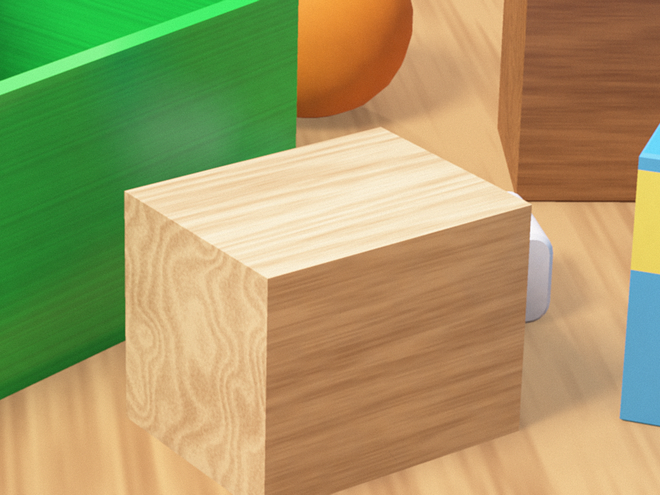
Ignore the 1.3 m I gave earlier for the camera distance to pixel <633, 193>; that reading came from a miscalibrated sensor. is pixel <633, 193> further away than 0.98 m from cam no
